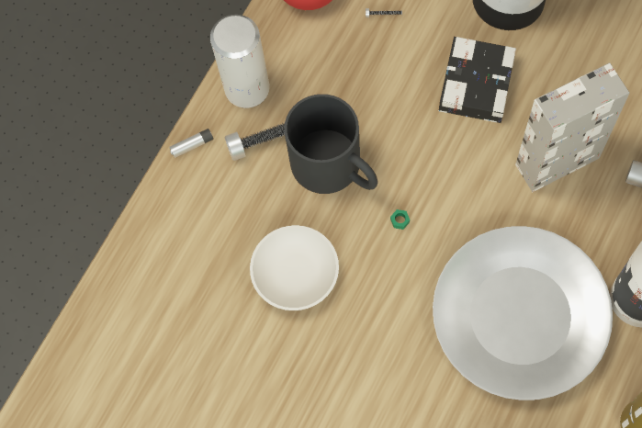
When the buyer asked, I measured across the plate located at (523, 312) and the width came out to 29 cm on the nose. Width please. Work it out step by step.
Real size ≈ 29.0 cm (as stated)
There's nothing to calculate: the width is 29.0 cm.
